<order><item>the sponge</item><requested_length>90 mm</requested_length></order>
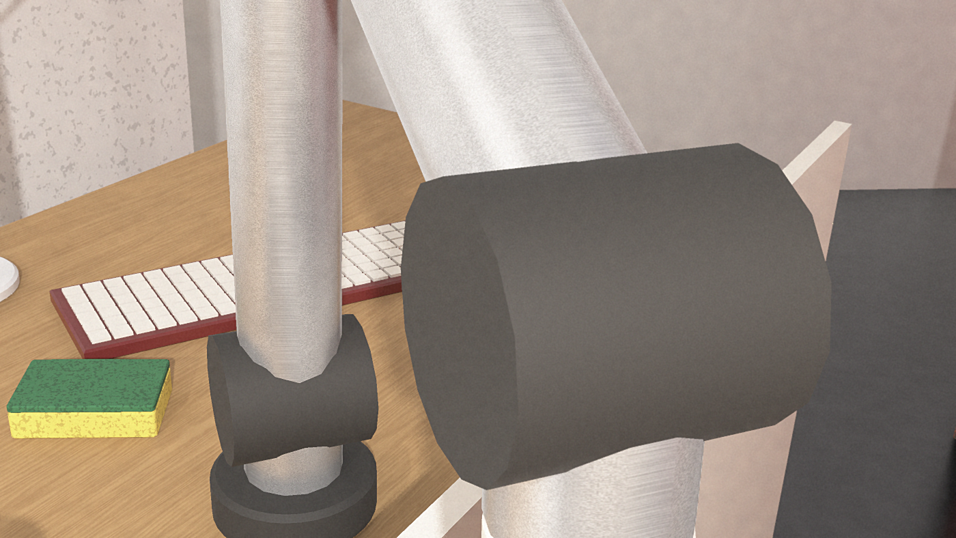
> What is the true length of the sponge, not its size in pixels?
115 mm.
